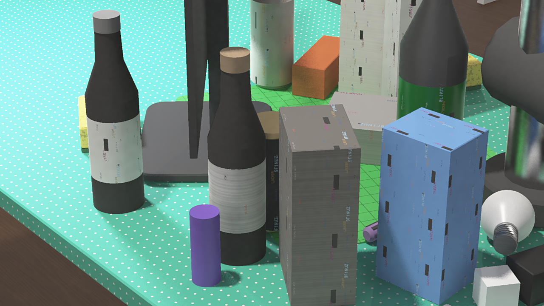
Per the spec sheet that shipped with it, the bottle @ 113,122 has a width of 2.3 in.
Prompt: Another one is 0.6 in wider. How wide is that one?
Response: 2.9 in

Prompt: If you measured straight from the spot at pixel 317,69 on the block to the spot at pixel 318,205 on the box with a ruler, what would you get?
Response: 20.1 in

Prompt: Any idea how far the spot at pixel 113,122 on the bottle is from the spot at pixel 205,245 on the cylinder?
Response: 7.7 in

